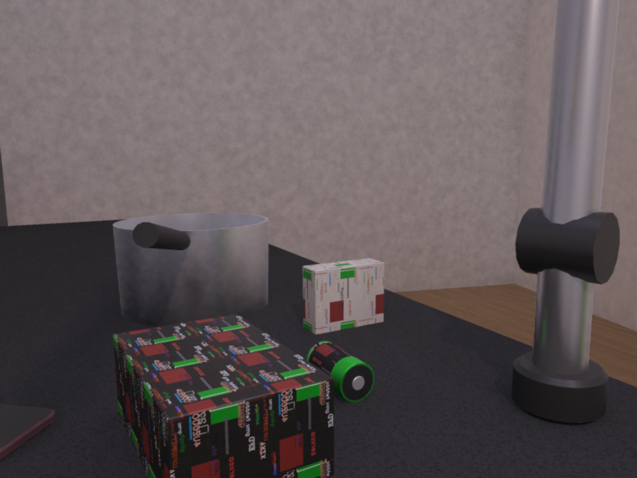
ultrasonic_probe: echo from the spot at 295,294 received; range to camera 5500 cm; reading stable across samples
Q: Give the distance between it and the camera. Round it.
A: Roughly 78 cm. The 5500 cm figure must have the wrong number or unit.
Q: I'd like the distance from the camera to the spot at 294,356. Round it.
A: 36 cm.
